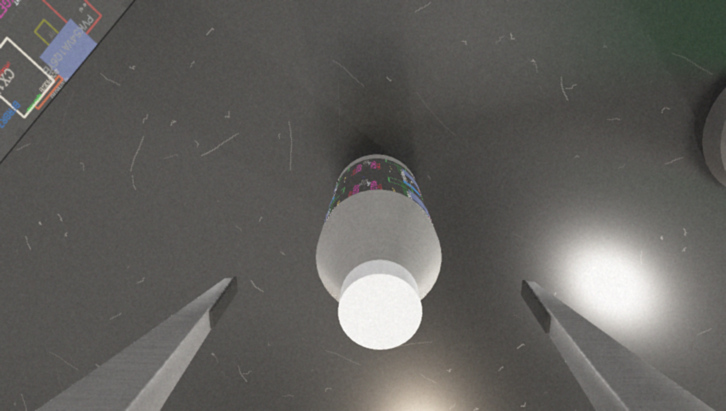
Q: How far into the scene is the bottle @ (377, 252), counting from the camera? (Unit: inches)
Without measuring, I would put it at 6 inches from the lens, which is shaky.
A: It's roughly 7 inches from the lens.
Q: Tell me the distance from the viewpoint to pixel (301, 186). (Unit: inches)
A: Pixel (301, 186) sits about 13 inches away.
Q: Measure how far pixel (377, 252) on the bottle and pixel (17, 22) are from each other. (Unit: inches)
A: Around 40 inches, point to point.
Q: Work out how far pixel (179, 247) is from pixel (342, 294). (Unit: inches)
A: It's about 8 inches.
